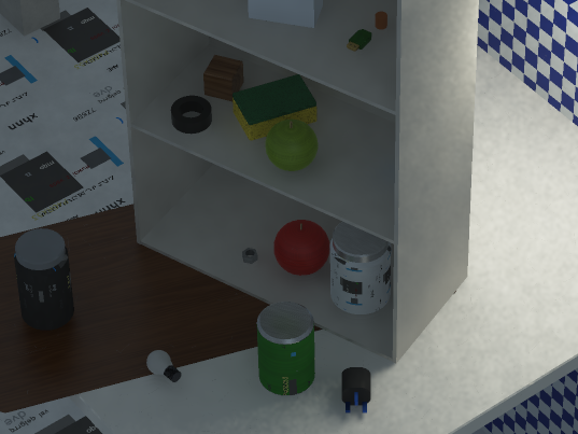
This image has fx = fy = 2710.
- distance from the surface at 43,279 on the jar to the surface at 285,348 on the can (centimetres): 34
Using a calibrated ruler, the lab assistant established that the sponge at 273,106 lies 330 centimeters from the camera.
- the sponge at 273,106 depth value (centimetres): 330
